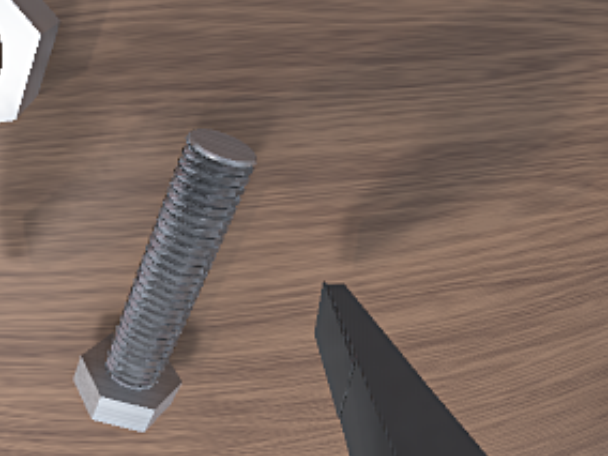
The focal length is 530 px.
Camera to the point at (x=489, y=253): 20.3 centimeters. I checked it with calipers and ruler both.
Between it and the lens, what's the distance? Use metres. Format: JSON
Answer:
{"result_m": 0.203}
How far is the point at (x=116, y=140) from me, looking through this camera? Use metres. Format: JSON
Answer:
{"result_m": 0.151}
